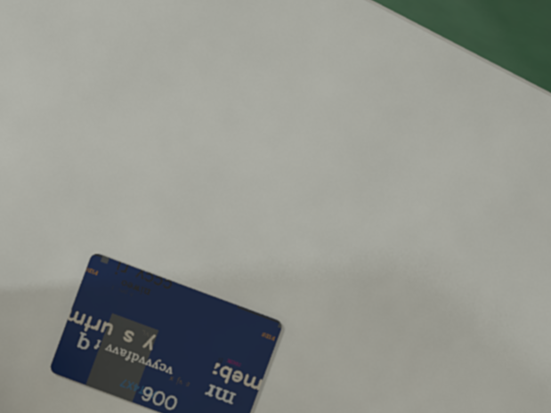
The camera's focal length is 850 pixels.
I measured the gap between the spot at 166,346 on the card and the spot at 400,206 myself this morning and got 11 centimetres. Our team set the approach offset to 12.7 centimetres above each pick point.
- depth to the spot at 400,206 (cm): 34.5
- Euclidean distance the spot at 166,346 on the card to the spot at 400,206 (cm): 11
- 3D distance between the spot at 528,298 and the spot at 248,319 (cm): 11.3
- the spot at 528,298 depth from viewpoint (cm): 34.5
